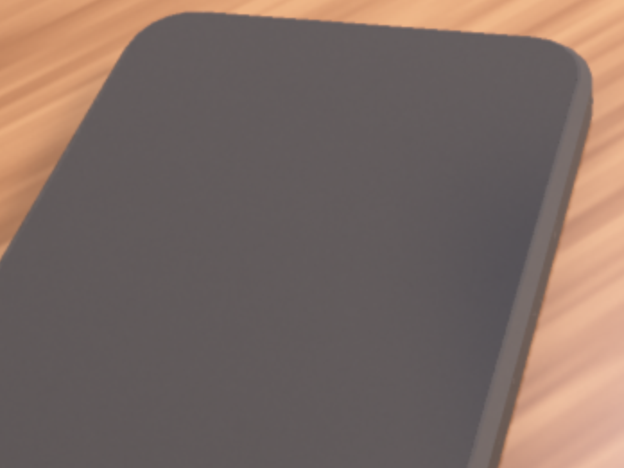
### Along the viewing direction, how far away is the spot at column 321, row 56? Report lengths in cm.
22.7 centimeters

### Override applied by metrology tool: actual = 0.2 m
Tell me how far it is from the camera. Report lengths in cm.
20 centimeters

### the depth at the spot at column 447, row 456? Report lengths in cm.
15.2 centimeters

